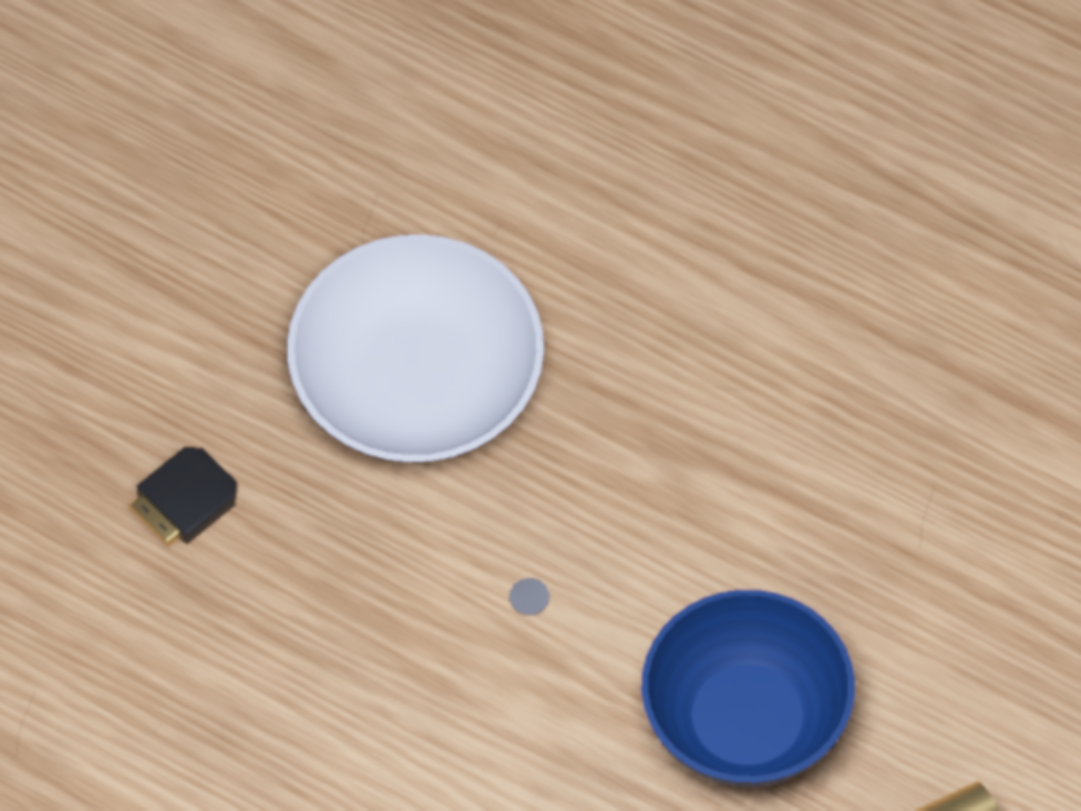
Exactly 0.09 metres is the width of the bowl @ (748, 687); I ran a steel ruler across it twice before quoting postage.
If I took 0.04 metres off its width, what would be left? 0.05 metres.
